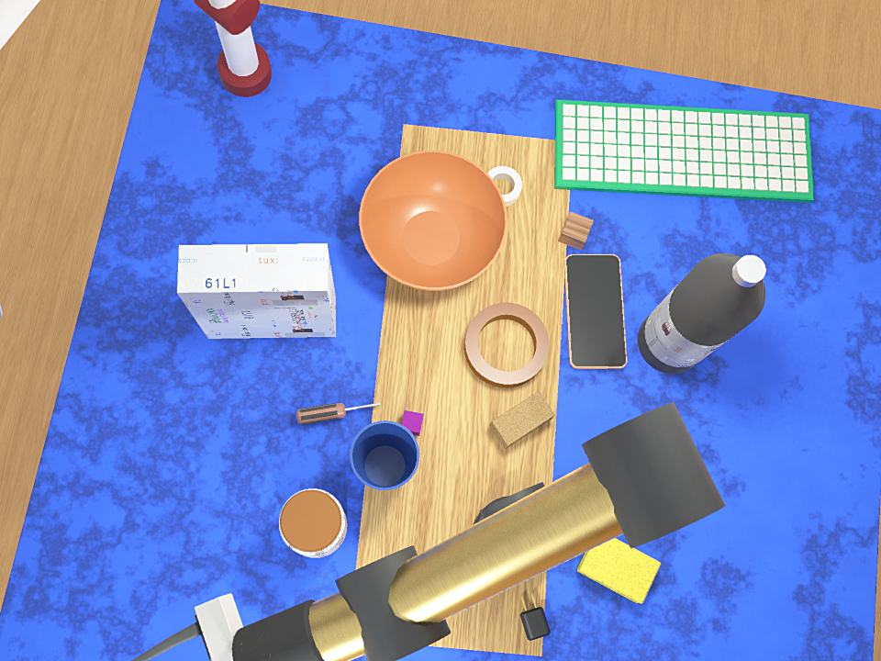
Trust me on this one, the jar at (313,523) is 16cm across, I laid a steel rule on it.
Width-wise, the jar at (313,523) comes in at 16cm.
